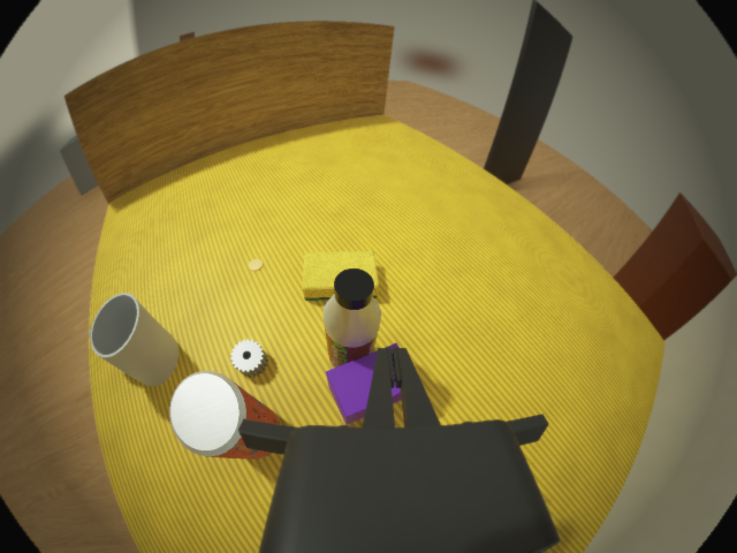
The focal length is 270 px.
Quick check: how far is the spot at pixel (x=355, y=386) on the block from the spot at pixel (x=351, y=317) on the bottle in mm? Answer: around 71 millimeters
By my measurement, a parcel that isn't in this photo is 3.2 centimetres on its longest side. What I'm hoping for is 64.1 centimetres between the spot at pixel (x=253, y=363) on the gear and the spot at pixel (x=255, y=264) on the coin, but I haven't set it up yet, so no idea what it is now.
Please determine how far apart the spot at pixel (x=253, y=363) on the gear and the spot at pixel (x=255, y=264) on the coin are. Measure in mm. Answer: around 169 millimeters
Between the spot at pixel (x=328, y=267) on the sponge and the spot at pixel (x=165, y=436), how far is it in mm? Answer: around 313 millimeters
